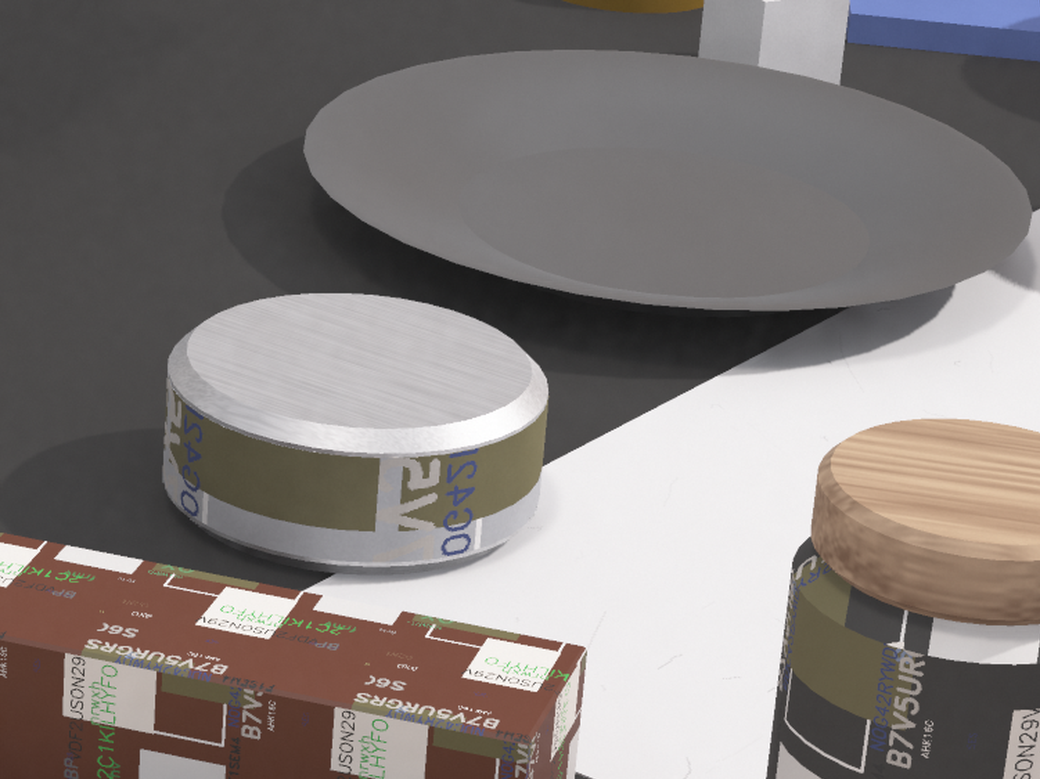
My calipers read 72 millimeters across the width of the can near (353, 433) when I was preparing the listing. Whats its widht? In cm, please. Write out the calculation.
Actual size = 7.2 cm (as stated)
So the width is 7.2 cm.
